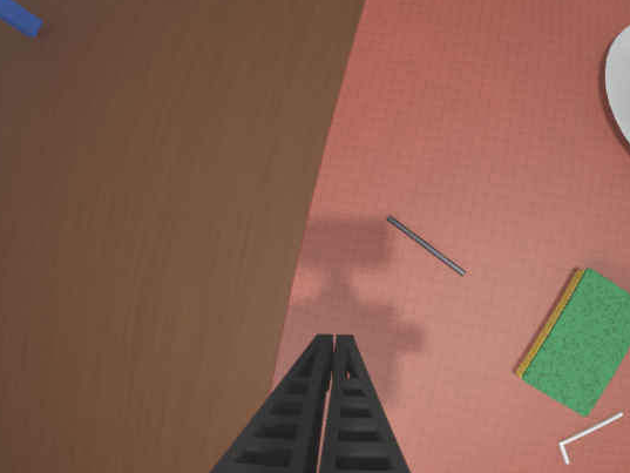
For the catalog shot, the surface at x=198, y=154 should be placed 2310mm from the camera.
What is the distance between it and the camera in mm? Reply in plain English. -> Measured from the camera, the surface at x=198, y=154 is 1366mm away.
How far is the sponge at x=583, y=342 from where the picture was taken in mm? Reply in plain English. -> The camera is separated from the sponge at x=583, y=342 by 290mm.
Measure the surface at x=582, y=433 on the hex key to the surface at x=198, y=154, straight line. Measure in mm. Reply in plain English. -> A string stretched from the surface at x=582, y=433 on the hex key to the surface at x=198, y=154 would measure 1301mm.
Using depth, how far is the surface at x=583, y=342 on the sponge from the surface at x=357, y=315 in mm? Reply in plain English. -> A string stretched from the surface at x=583, y=342 on the sponge to the surface at x=357, y=315 would measure 195mm.
